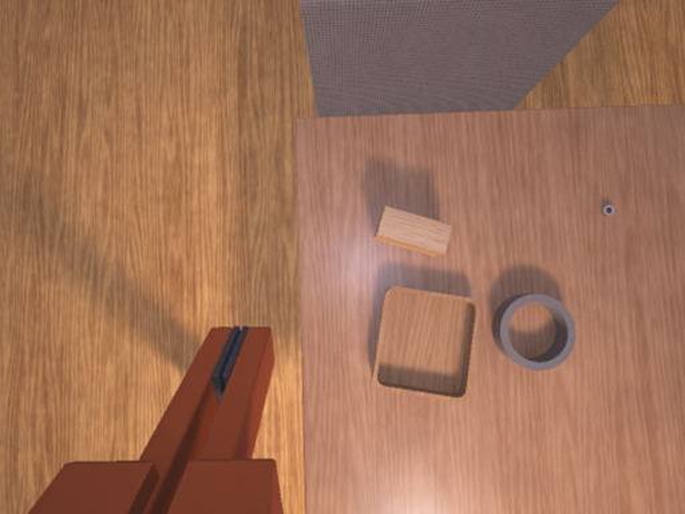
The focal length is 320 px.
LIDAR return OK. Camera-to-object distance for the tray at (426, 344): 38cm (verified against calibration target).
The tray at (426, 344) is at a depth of 38cm.
